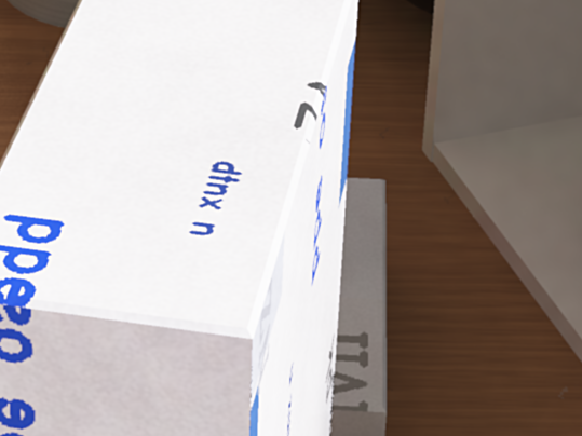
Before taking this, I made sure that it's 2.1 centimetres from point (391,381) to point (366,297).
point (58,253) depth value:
19.9 centimetres
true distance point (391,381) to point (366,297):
2.1 centimetres
